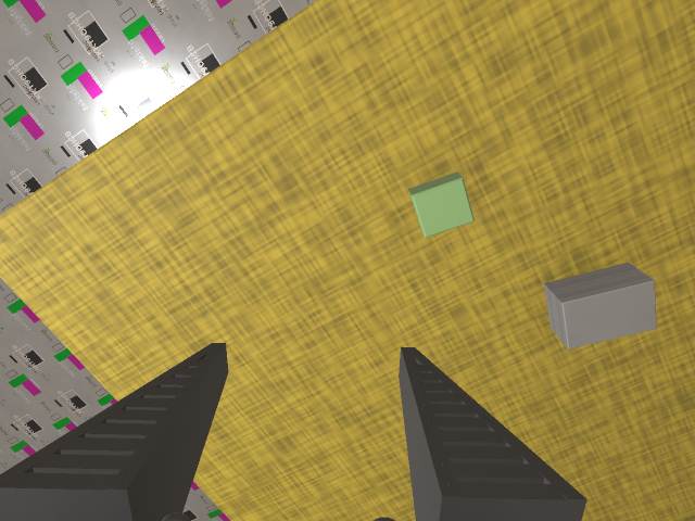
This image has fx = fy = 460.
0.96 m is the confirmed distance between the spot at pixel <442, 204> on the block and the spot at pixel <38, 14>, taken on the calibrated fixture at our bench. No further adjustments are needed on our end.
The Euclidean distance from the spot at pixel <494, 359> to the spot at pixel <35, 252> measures 0.433 m.
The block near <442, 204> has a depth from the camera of 0.365 m.
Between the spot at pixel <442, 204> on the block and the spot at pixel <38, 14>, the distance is 0.96 m.
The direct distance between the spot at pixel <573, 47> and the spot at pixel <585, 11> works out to 0.024 m.
